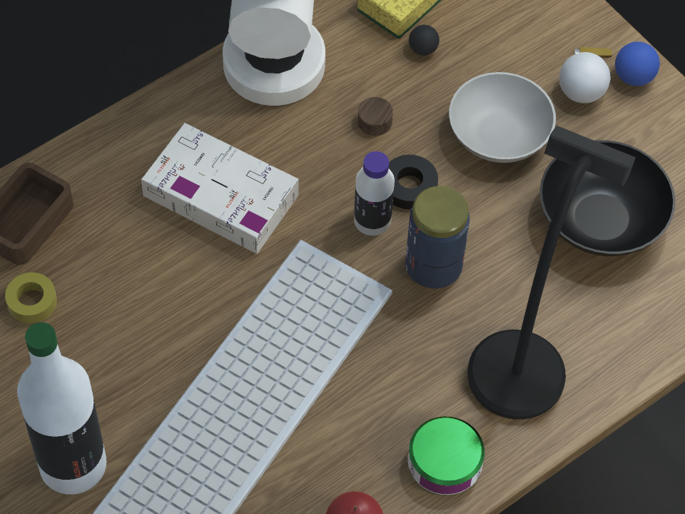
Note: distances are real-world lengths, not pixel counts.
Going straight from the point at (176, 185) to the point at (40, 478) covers 0.4 m.
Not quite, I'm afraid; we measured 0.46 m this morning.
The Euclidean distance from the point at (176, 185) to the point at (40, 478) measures 0.46 m.
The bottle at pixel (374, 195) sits 2.47 m from the camera.
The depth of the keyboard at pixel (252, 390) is 2.41 m.
